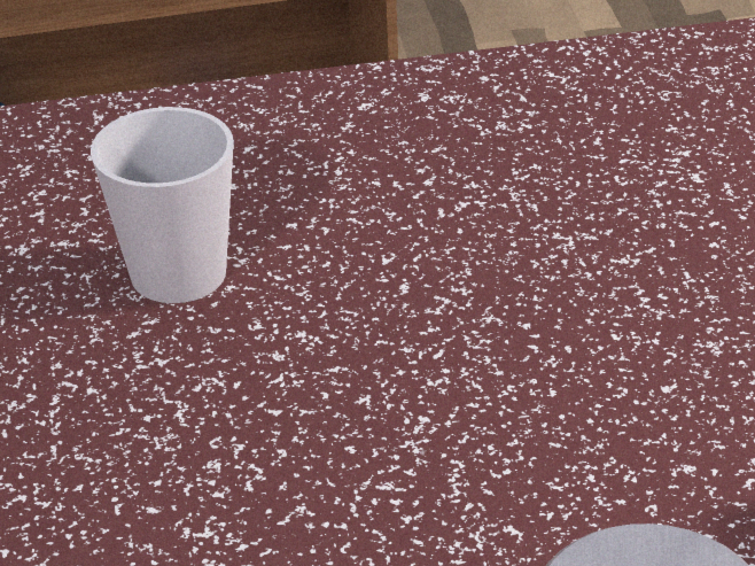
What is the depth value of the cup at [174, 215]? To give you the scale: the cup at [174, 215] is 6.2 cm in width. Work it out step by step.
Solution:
Actual span = 6.2 cm (your figure)
Edge pixels: (112, 223), (230, 184)
Span in the image = sqrt((230 - 112)**2 + (223 - 184)**2) = 124 px
Focal length ~ 2040 px
Distance = focal length * actual span / span in the image = 2040 * 6.2 / 124 = 102.0 cm
